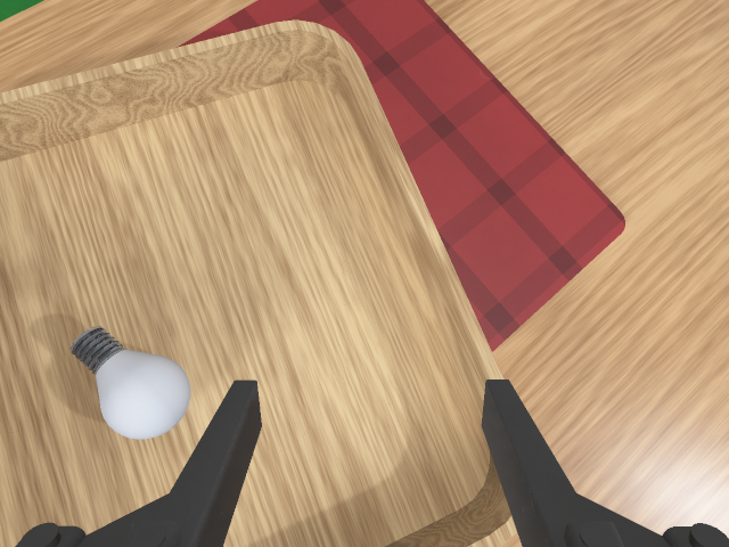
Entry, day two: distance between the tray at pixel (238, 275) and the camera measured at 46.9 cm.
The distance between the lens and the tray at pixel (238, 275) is 46.9 cm.
